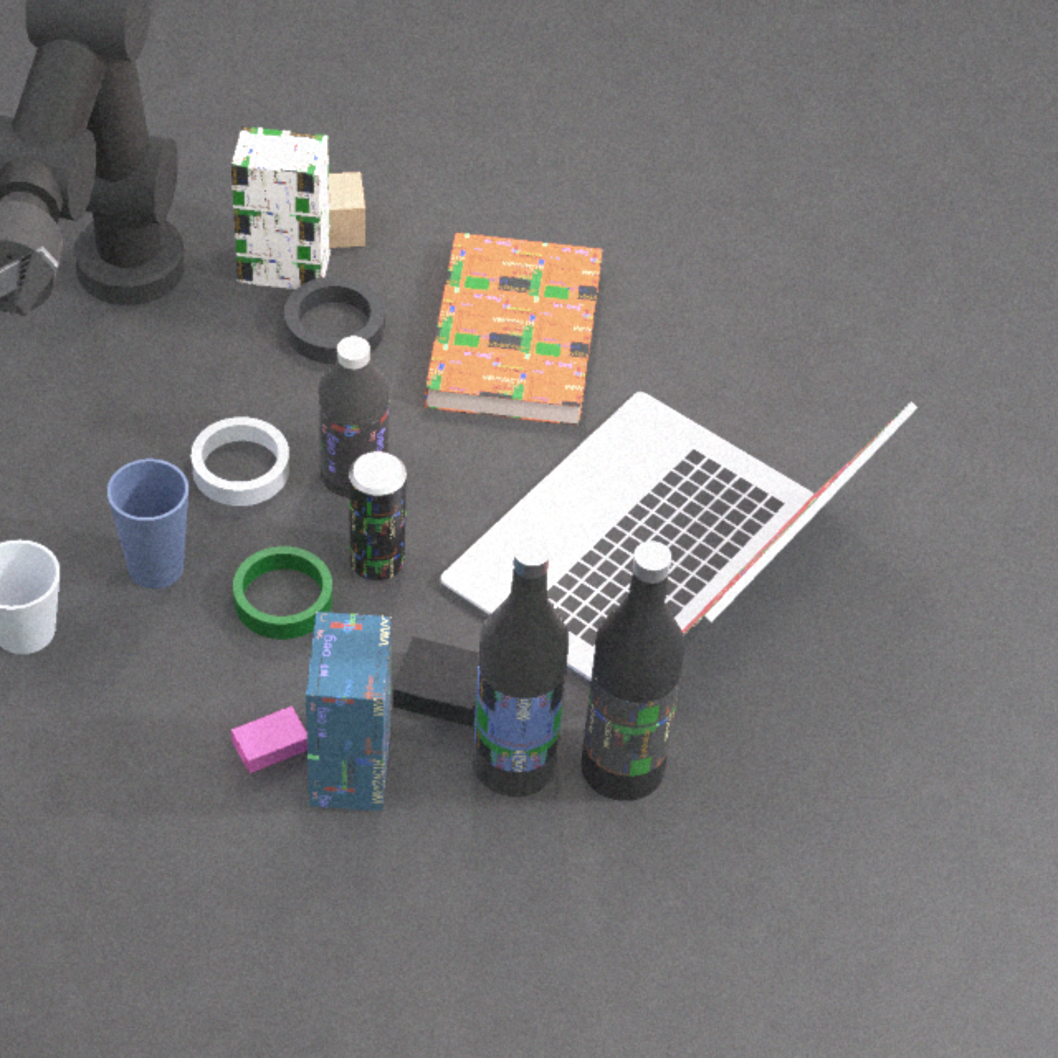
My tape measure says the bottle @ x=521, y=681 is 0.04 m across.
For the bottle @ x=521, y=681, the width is 0.04 m.
